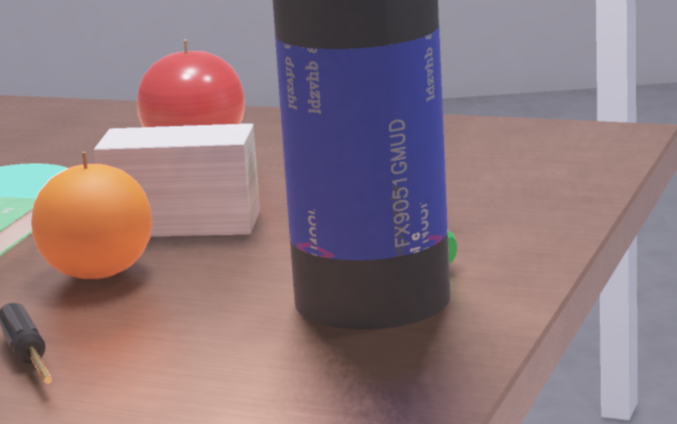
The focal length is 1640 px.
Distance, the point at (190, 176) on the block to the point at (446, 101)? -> 306.1 centimeters
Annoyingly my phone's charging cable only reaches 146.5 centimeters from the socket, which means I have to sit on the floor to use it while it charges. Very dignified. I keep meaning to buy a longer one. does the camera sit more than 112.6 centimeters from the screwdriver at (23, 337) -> nope
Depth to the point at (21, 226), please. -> 106.1 centimeters
